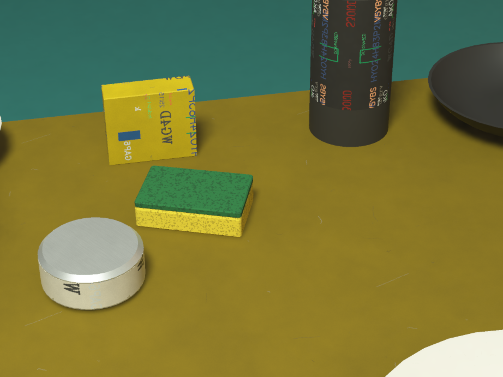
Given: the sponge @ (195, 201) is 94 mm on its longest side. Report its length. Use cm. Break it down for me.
True span ≈ 9.4 cm (your figure)
There's nothing to calculate: the length is 9.4 cm.
